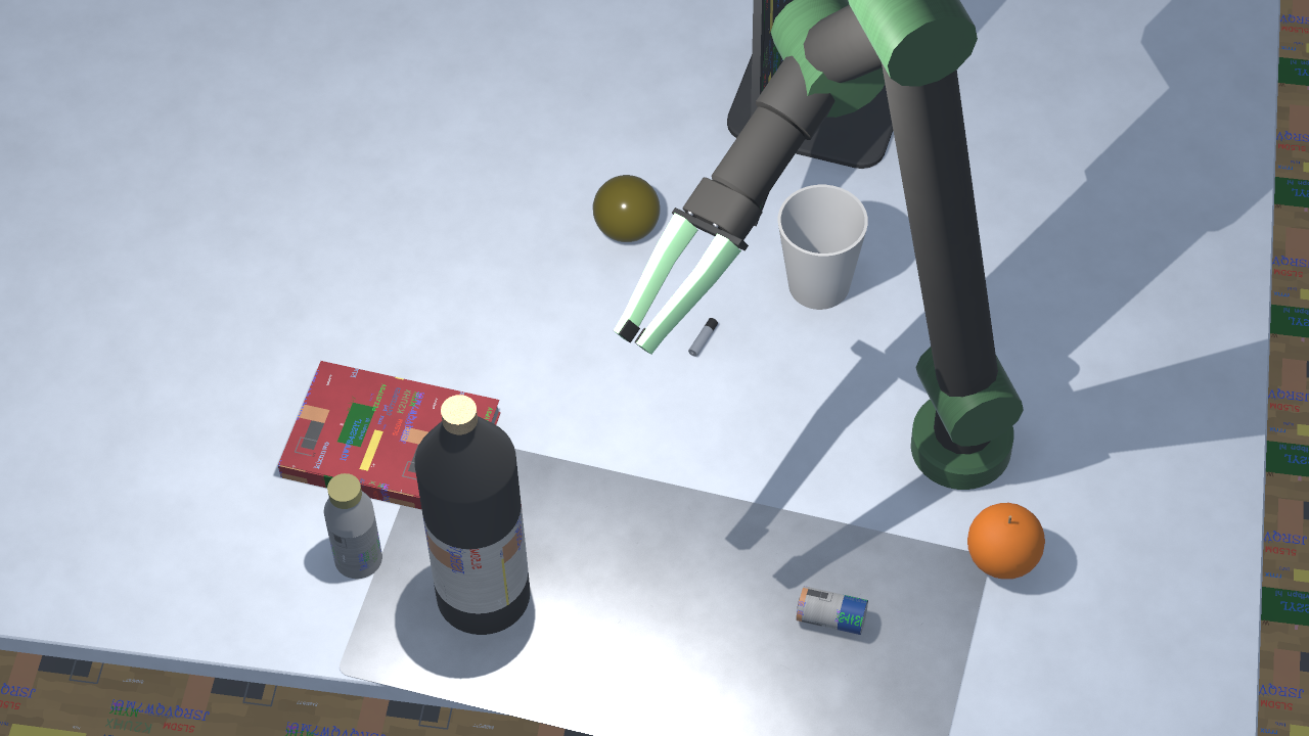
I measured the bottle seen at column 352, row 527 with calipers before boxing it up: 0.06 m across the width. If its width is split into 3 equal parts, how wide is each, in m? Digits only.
0.02
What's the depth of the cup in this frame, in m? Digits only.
3.72
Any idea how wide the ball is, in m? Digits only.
0.09
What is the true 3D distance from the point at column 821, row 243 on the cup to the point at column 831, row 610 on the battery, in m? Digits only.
0.57
